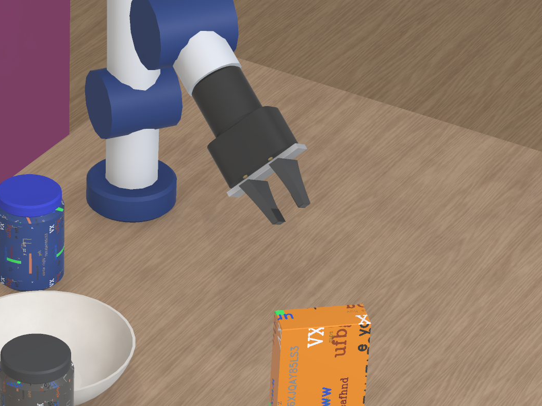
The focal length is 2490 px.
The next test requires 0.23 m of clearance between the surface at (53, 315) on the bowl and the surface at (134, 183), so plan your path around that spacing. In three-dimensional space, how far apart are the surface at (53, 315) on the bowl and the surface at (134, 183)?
Close to 0.28 m.
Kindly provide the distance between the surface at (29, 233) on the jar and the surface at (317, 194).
I get 0.42 m.
